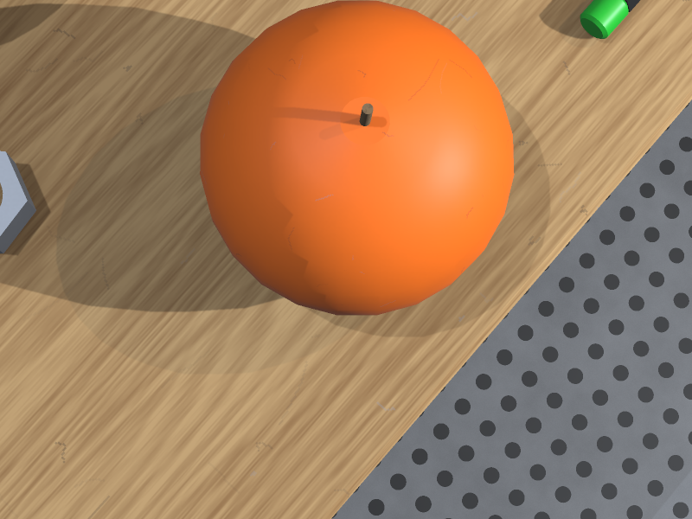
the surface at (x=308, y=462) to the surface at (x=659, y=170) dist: 0.82 m
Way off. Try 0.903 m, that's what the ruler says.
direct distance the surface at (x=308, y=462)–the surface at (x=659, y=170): 0.903 m
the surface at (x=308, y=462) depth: 0.403 m
